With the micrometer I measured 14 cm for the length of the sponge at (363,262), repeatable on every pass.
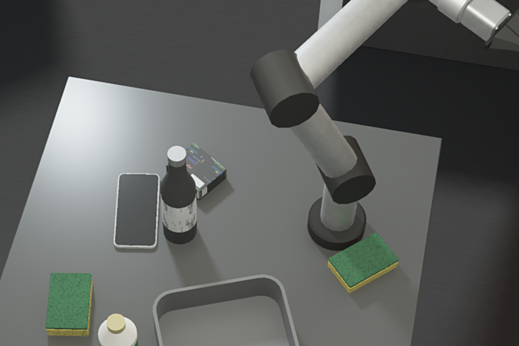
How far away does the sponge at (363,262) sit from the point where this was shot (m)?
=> About 2.83 meters.
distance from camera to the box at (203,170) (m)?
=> About 2.95 meters.
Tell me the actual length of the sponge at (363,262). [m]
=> 0.14 meters.
